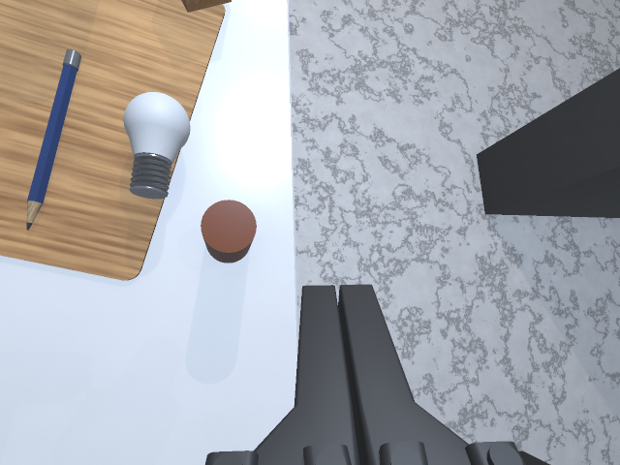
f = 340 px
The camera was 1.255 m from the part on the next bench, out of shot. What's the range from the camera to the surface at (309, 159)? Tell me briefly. The distance from the camera to the surface at (309, 159) is 1.254 m.
